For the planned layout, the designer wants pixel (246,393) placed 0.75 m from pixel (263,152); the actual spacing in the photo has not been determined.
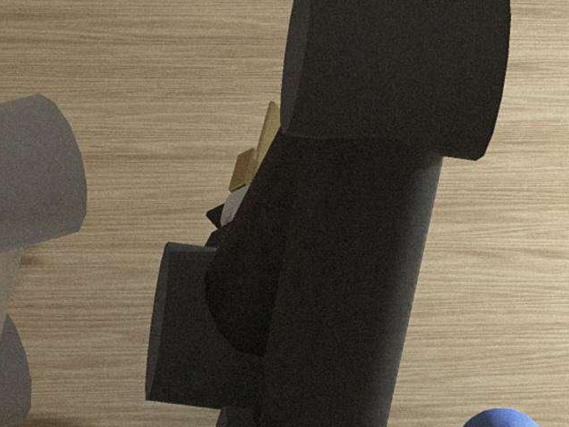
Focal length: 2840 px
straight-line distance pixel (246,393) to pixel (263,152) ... 0.25 m.
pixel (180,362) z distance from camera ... 1.85 m.
